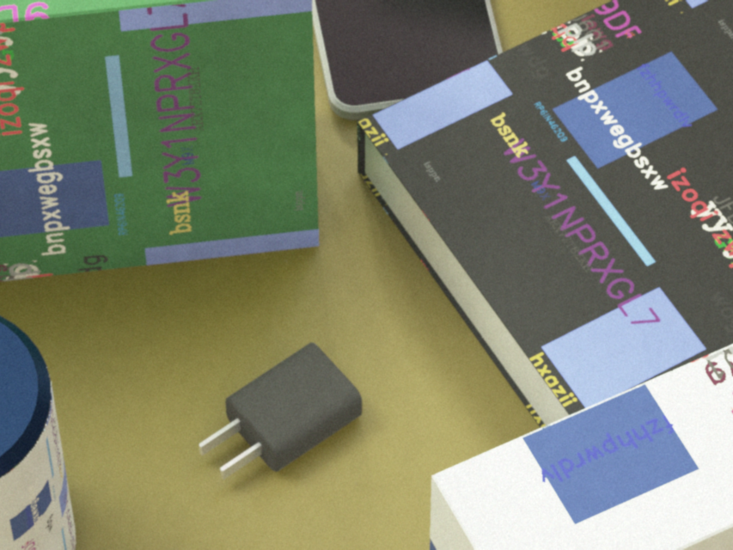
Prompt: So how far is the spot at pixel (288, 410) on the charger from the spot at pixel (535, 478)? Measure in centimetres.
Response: 11.9 centimetres.

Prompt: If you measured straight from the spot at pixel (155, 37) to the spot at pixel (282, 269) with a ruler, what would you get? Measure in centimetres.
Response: 14.5 centimetres.

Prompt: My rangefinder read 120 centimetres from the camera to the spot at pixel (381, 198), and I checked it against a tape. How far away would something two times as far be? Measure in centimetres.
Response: 240 centimetres.

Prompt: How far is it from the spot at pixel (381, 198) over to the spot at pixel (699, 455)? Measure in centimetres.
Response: 19.8 centimetres.

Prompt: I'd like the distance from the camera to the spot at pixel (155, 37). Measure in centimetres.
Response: 107.2 centimetres.

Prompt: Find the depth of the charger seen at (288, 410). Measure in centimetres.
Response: 113.1 centimetres.

